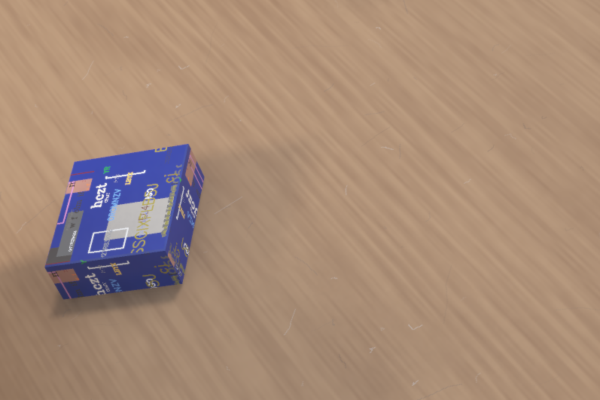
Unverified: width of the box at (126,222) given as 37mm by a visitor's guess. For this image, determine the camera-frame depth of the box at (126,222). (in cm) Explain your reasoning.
True span: about 7.7 cm
Opposite edges: (55, 231), (196, 212)
Span in pixels = sqrt((196 - 55)^2 + (231 - 212)^2) = 142 px
Focal length: about 1840 px
Depth = focal length * true span / span in pixels = 1840 * 7.7 / 142 = 99.8 cm
